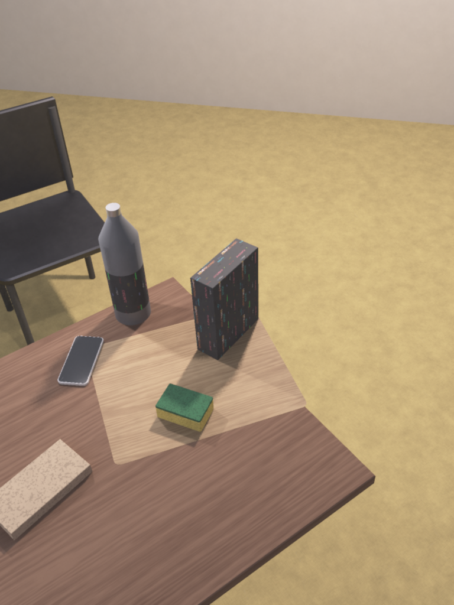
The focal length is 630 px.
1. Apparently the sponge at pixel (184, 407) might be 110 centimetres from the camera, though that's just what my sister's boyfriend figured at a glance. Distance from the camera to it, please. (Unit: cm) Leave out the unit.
128.2
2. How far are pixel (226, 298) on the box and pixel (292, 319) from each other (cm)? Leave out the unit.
130.5
